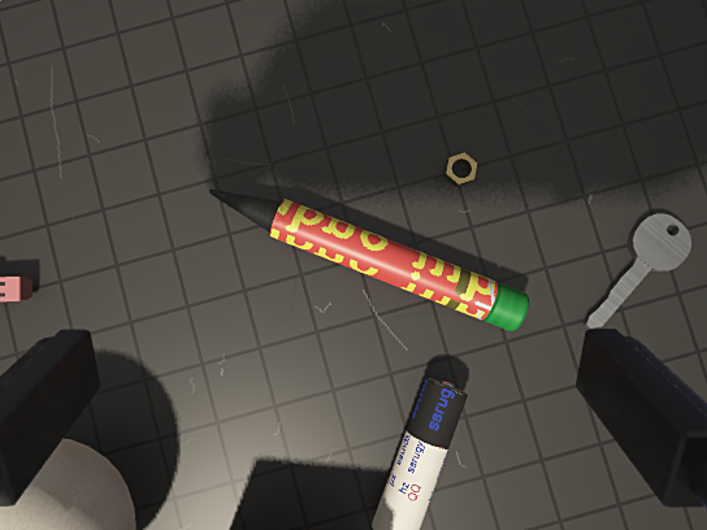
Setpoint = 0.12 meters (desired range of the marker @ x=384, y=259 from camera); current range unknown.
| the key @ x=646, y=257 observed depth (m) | 0.178 |
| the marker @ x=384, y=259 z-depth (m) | 0.166 |
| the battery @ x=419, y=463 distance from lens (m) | 0.162 |
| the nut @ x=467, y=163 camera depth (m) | 0.179 |
